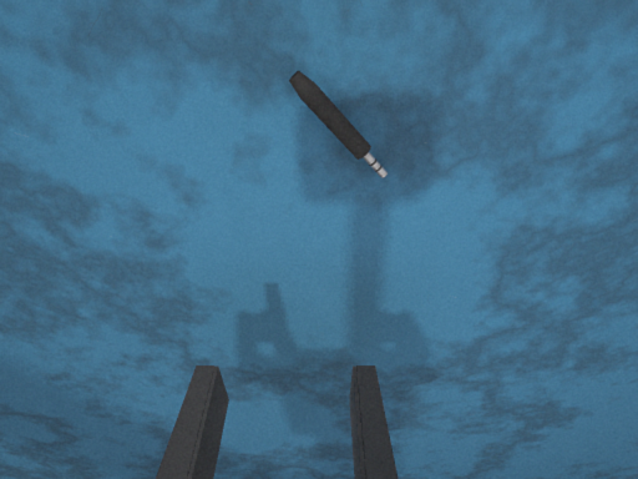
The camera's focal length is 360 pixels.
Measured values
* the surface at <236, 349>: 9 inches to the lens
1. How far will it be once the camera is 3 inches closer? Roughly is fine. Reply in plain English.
That would be 6 inches.
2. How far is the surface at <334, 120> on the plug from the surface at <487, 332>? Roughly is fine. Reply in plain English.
Between the surface at <334, 120> on the plug and the surface at <487, 332>, the distance is 6 inches.
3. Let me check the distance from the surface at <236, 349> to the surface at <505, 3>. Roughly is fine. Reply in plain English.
Taking depth into account, the surface at <236, 349> and the surface at <505, 3> are 8 inches apart.
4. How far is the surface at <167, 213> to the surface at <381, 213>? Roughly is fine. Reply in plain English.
As the crow flies, the surface at <167, 213> to the surface at <381, 213> is 4 inches.
